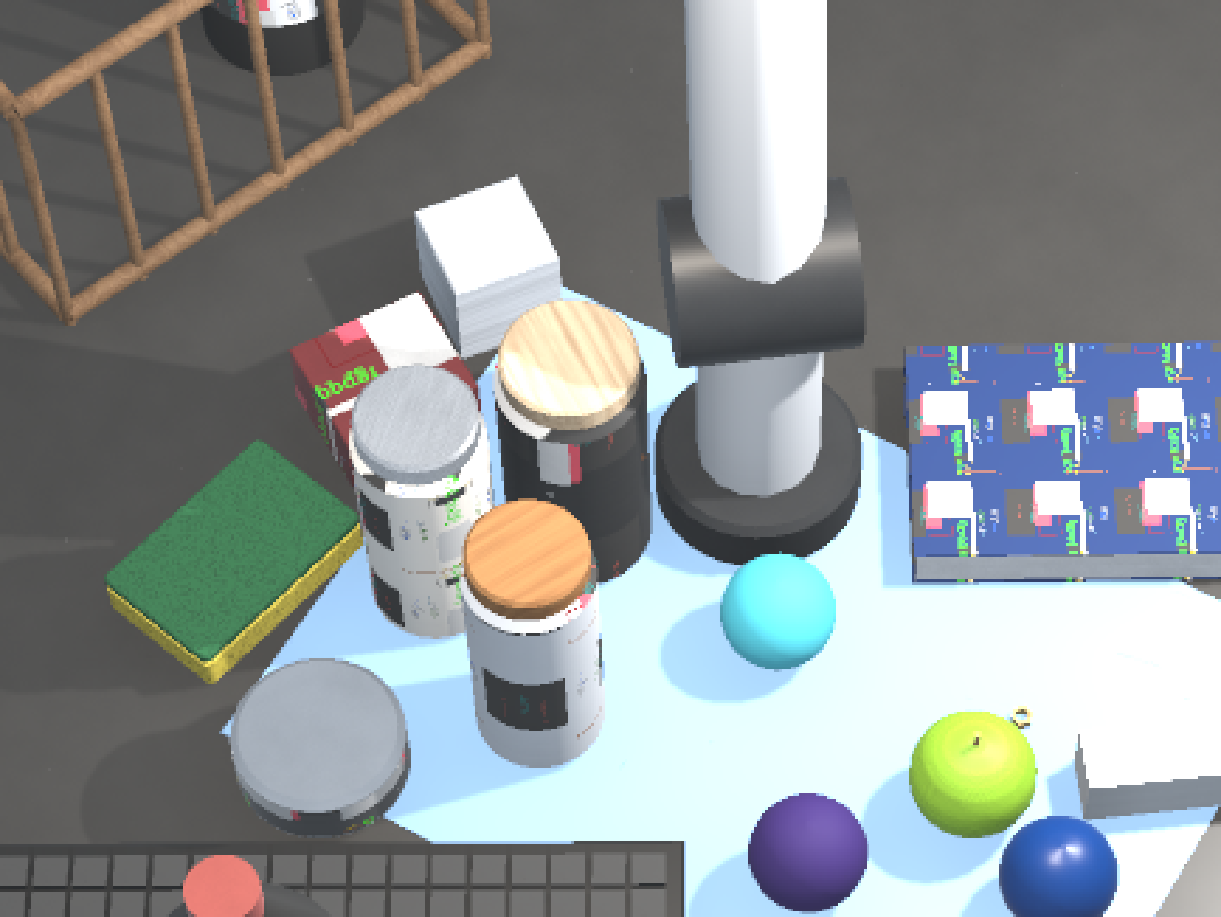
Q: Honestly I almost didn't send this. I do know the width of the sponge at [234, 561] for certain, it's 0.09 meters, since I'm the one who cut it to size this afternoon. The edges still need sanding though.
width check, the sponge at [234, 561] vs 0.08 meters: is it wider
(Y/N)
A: Y
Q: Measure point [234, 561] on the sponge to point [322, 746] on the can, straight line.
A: 0.14 meters
